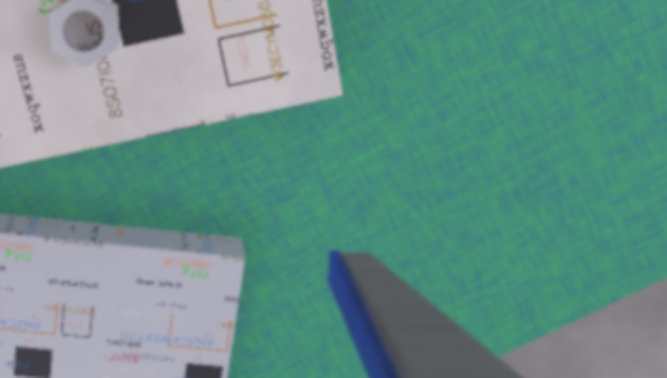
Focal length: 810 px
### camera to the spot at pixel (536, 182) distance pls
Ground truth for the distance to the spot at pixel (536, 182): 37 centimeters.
37 centimeters

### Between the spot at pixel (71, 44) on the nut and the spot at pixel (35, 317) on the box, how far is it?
12 centimeters

